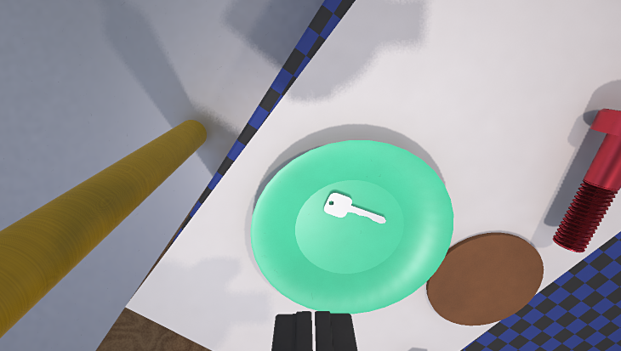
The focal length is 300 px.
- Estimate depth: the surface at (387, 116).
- 8.2 inches
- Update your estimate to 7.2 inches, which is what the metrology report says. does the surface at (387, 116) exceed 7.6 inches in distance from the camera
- no
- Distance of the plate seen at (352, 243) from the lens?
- 8.4 inches
